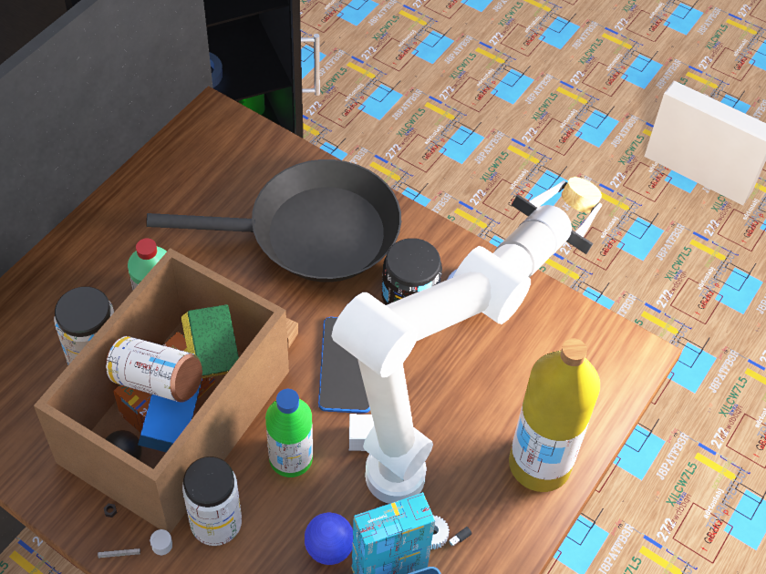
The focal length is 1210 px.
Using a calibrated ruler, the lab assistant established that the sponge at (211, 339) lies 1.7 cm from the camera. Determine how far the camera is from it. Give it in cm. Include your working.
1.7 cm can't be right, so I'll go by the picture.
True size ≈ 9.3 cm
Edges: (204, 308), (217, 374)
Size in the image = √((217 - 204)² + (374 - 308)²) = 67 px
Distance from the camera = focal length · true size / size in the image = 1210 · 9.3 / 67 = 168.0 cm
